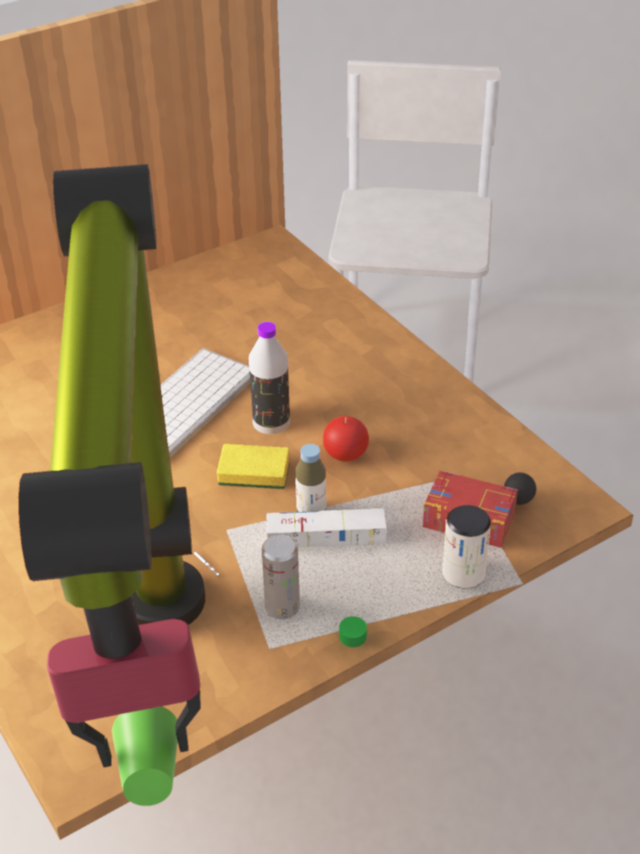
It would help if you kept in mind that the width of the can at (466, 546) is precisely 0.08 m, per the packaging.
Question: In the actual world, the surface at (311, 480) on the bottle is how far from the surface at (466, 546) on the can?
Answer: Straight line: 0.34 m.

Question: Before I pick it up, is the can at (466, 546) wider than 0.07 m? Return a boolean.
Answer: True

